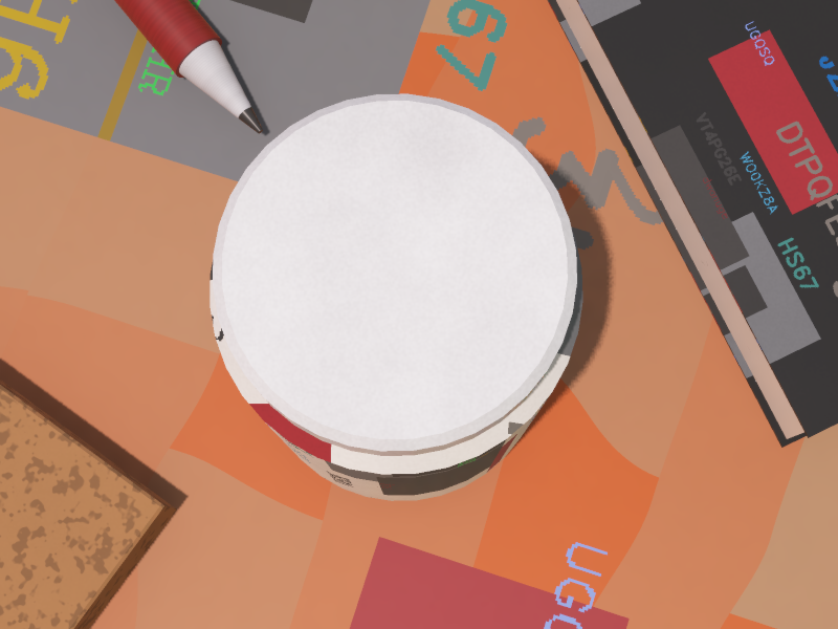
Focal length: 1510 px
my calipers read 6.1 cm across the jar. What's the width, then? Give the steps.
Physical size = 6.1 cm (your figure)
So the width is 6.1 cm.
